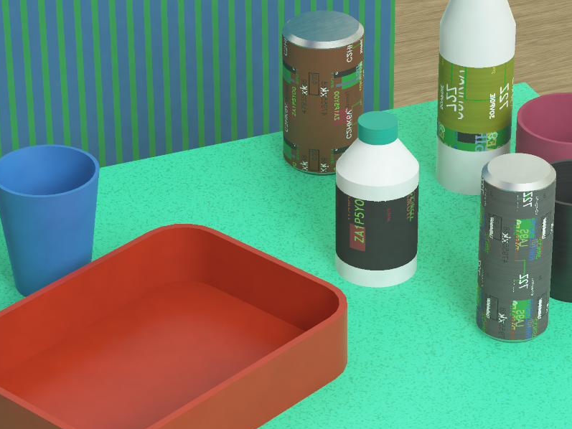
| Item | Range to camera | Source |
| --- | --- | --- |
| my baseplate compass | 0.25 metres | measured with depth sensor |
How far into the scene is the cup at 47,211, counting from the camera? 1.81 metres.
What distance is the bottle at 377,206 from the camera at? 1.84 metres.
